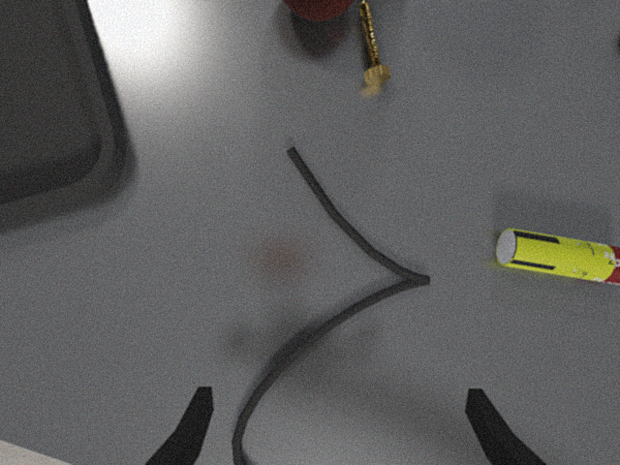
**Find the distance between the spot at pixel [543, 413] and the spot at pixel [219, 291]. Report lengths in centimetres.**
Around 19.6cm, point to point.

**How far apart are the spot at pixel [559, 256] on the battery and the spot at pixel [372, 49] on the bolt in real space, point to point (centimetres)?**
It's about 15.1cm.

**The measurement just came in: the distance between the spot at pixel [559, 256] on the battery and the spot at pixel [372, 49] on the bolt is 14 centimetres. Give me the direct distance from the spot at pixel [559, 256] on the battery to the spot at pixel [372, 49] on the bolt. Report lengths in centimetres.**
No need to estimate: it's 14cm.

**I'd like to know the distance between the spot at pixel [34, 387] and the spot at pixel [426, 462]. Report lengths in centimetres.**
I get 19.9cm.

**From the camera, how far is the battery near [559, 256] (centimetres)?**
The camera is 20.4cm from the battery near [559, 256].

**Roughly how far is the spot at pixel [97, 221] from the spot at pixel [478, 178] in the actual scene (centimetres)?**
It comes to 20cm.

